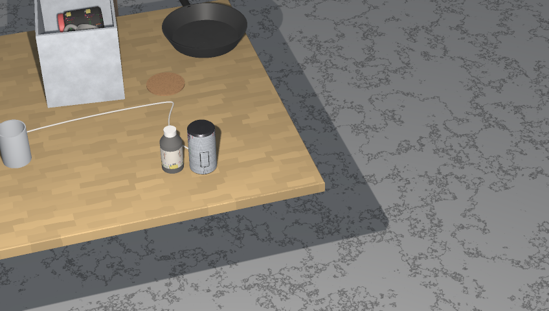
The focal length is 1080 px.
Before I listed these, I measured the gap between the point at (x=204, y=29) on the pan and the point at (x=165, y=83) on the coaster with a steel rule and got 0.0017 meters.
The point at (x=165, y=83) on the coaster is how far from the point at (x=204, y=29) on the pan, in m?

About 0.28 meters, going by the photo. Is 0.0017 meters a typo?

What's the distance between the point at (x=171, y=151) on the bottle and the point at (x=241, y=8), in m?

Around 2.48 meters.

